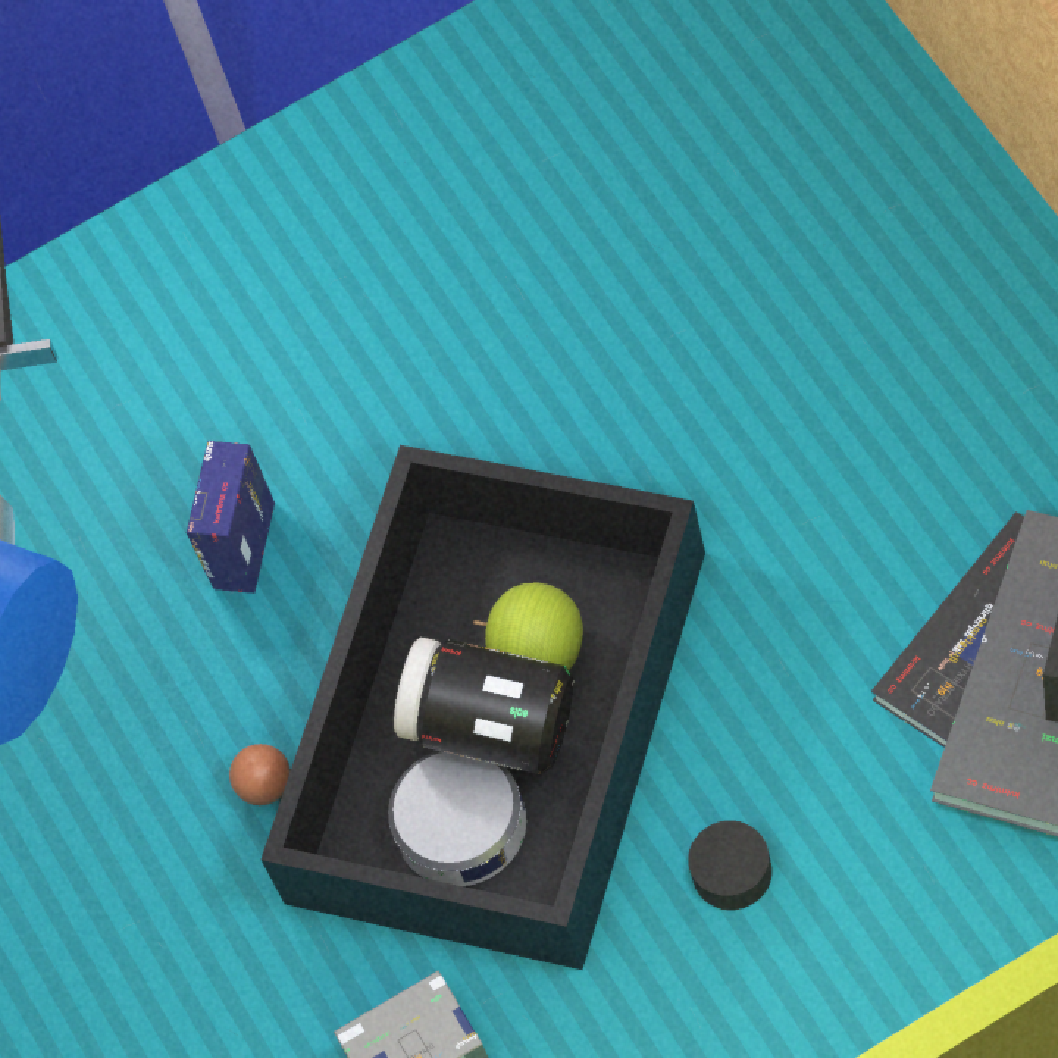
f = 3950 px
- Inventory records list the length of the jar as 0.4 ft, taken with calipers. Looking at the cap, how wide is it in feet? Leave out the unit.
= 0.2
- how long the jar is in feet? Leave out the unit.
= 0.4
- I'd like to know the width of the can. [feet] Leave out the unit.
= 0.3
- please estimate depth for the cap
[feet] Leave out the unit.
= 9.3
